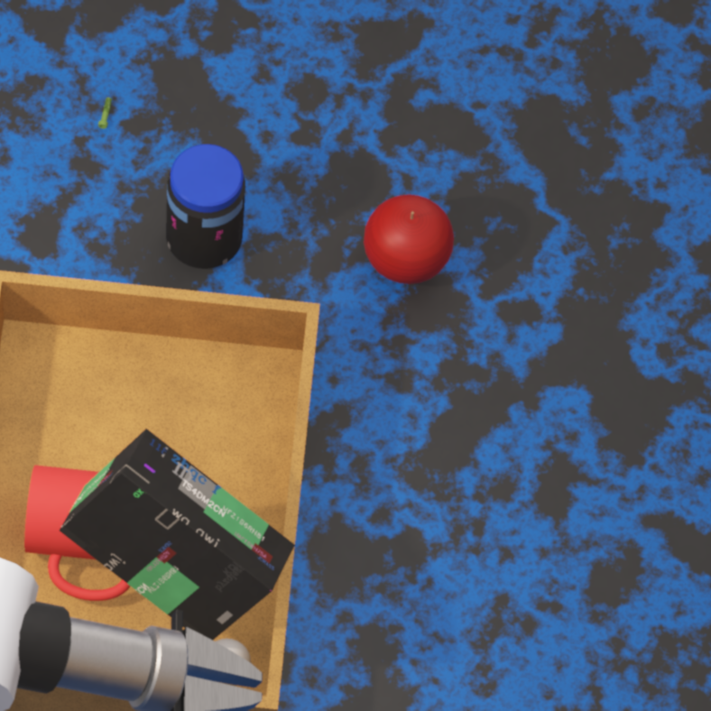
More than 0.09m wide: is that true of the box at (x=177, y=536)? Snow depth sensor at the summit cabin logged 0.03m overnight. yes
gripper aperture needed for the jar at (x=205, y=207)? approximately 0.07m
